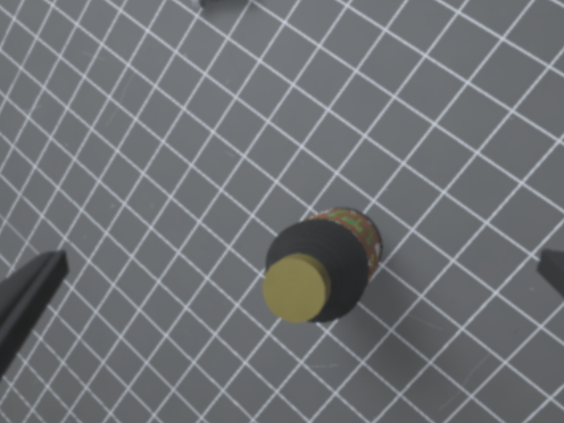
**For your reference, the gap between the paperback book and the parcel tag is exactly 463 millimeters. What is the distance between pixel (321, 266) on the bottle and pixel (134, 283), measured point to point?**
238 millimeters

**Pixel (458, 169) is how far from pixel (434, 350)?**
127 millimeters

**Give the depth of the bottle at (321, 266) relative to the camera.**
227 millimeters

